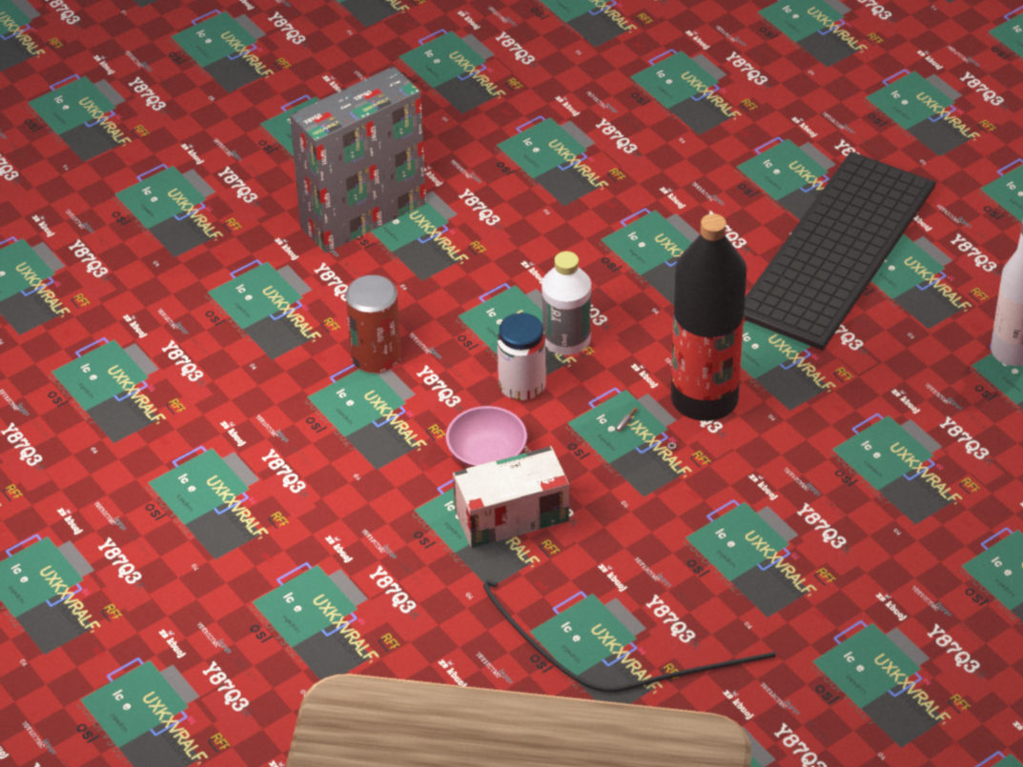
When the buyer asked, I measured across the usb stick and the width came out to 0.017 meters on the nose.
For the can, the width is 0.06 meters.
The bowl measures 0.1 meters across.
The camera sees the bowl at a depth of 3.6 meters.
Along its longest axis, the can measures 0.13 meters.
